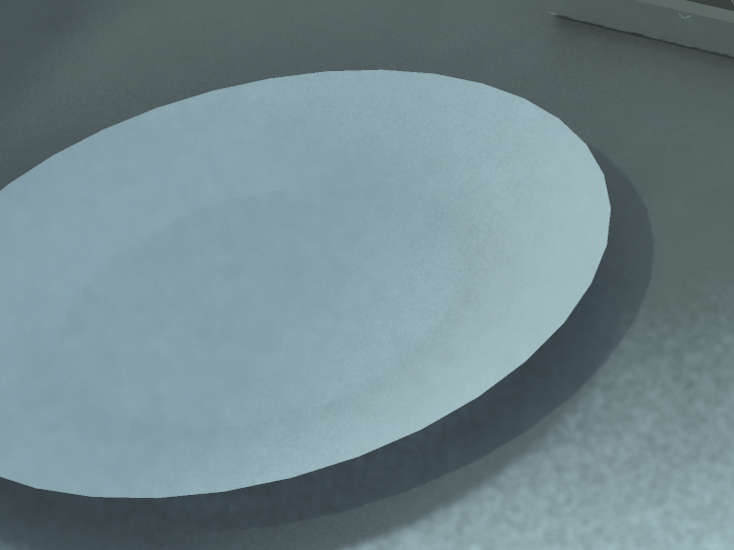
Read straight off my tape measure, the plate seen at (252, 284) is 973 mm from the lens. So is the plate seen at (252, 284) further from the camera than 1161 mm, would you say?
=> no
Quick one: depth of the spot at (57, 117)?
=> 1088 mm
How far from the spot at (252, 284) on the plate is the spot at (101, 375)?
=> 54 mm
